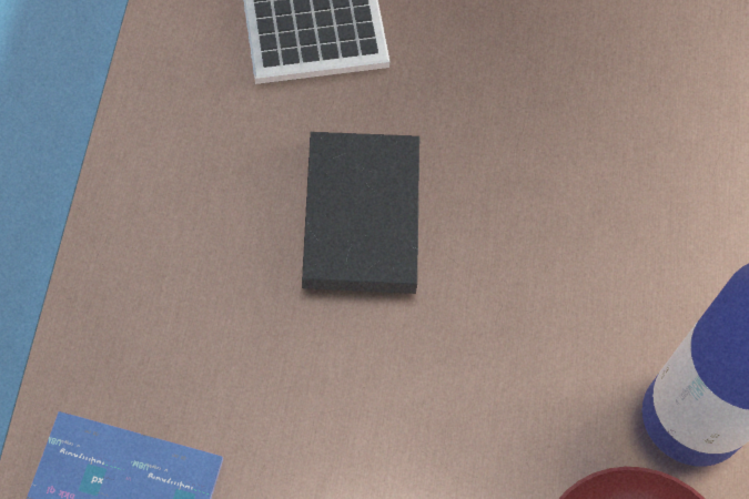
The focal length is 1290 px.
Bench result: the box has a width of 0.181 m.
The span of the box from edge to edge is 0.181 m.
